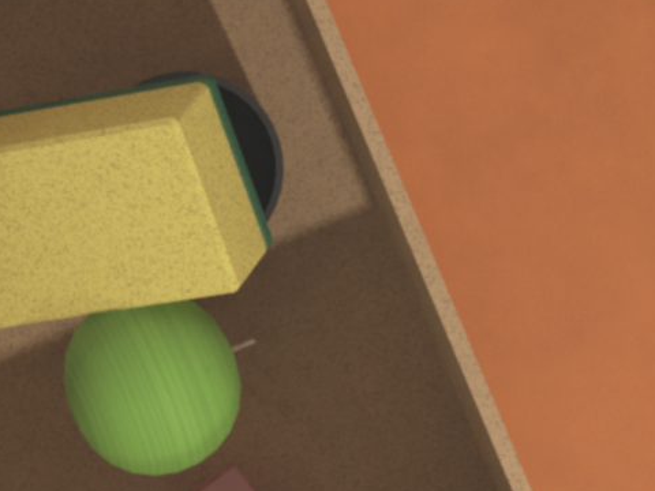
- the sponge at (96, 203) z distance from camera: 185 cm
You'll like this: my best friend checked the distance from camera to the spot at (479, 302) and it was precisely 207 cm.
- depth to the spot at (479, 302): 207 cm
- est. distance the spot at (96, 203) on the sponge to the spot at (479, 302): 22 cm
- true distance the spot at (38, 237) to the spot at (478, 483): 24 cm
